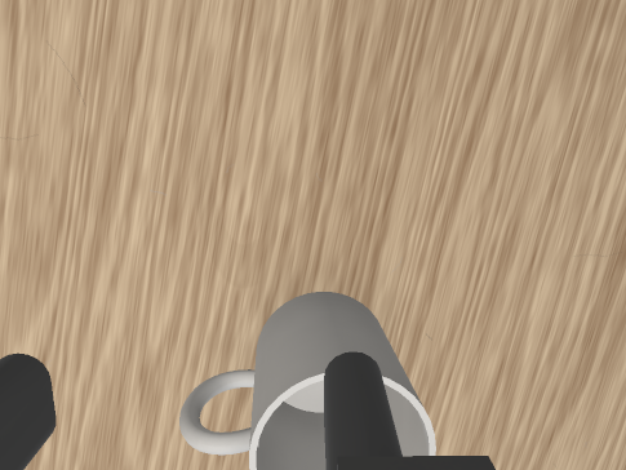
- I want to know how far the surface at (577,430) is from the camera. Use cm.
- 36.3 cm.
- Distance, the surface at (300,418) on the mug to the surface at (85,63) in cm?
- 23.6 cm.
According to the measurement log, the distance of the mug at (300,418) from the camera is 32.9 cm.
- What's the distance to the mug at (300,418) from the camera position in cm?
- 32.9 cm.
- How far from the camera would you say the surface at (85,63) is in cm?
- 29.4 cm.
